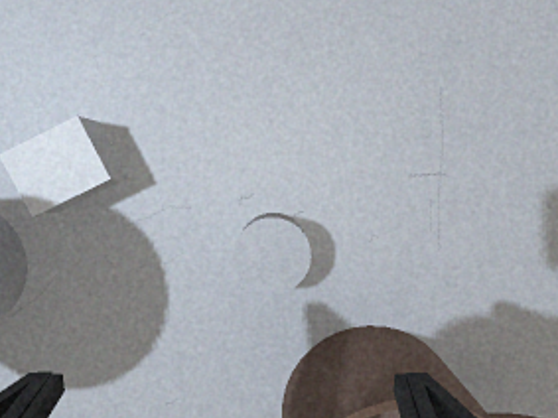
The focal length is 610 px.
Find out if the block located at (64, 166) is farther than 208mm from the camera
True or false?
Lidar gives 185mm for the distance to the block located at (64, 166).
false
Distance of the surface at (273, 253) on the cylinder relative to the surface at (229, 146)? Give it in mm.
42
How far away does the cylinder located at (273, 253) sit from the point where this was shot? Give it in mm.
188
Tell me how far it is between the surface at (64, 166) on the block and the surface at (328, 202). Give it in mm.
85
